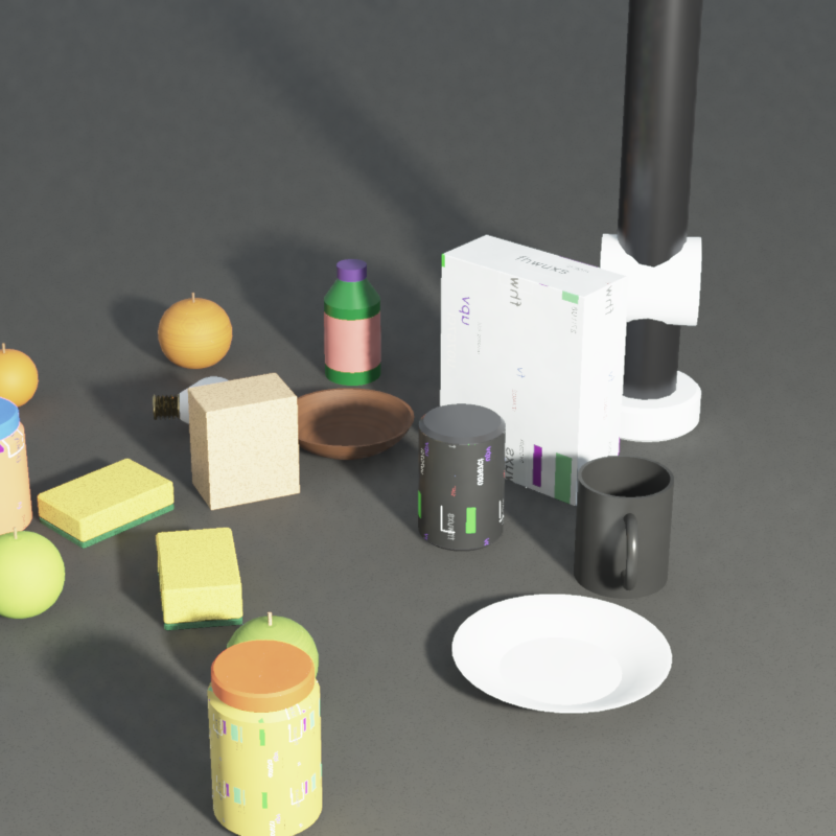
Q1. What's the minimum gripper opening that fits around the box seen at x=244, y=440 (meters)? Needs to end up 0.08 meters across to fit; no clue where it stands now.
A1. approximately 0.1 meters

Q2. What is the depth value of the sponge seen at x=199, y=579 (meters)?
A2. approximately 1.61 meters

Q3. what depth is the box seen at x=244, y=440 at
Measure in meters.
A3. approximately 1.77 meters

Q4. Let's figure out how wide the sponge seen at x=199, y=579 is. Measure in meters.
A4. approximately 0.06 meters

